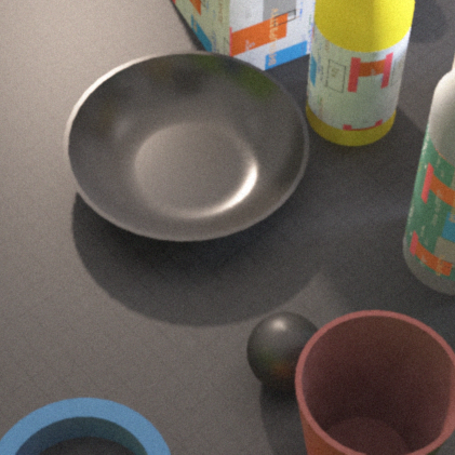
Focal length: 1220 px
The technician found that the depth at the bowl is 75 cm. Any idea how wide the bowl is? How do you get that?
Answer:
Distance ≈ 75.0 cm (as stated)
Opposite edges: (64, 145), (308, 145)
Apparent span = 308 - 64 = 244 px
Physical span = distance × apparent span / focal length = 75.0 × 244 / 1220 = 15.0 cm
